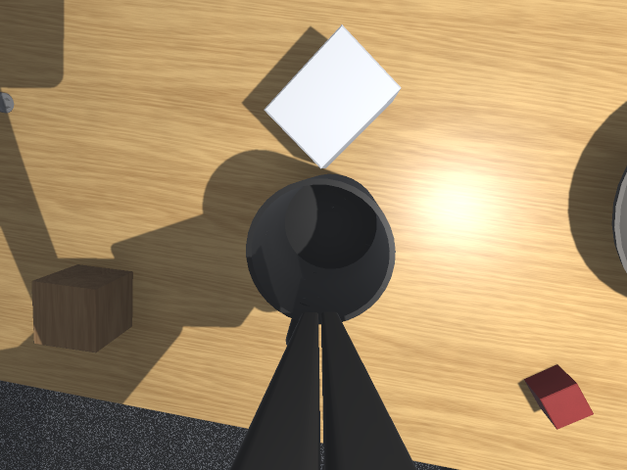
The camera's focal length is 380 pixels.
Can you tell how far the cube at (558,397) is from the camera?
282 mm.
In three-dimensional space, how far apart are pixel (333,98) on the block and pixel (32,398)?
That's roughly 1694 mm.
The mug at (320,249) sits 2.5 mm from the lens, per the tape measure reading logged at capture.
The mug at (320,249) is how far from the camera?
It looks closer to 305 mm, so I'd double-check that 2.5 mm.
